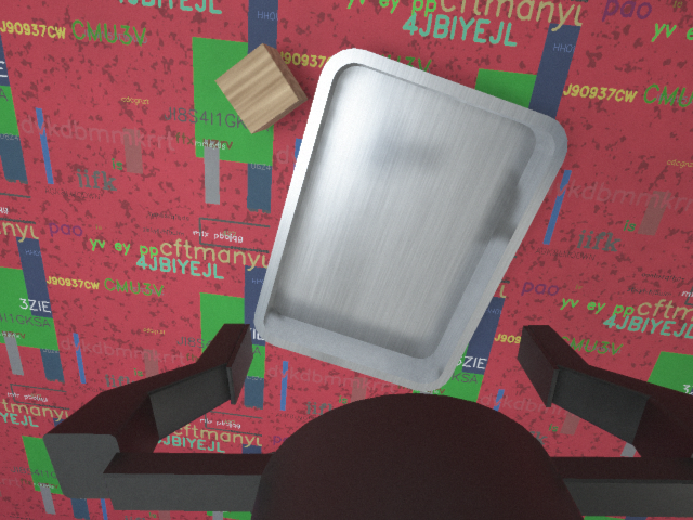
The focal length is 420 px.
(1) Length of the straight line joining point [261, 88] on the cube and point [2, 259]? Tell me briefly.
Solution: Straight line: 27.7 cm.
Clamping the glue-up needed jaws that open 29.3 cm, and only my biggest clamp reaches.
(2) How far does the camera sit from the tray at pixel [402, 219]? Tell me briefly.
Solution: Close to 31 cm.
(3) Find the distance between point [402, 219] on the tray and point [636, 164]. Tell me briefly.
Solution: Around 16.3 cm.
